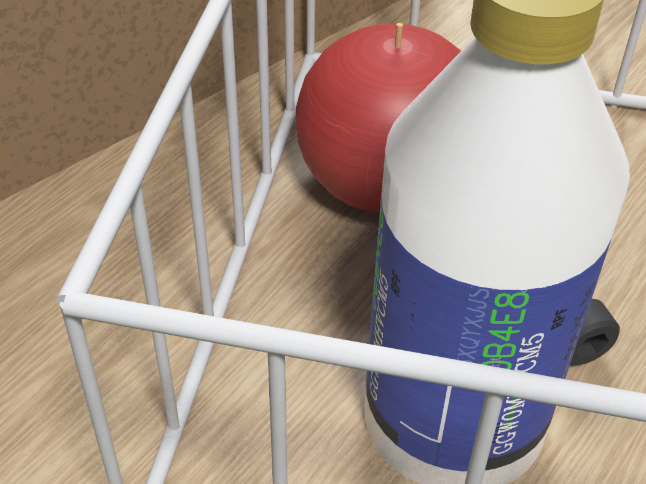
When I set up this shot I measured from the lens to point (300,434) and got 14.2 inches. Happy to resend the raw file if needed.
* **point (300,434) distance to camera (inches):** 14.2
